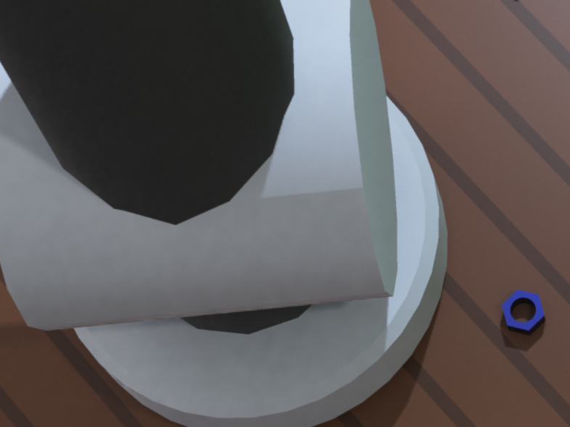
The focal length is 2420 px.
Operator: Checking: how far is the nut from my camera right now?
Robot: 80.8 centimetres.
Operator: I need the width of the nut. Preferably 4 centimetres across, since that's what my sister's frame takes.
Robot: 1.3 centimetres.
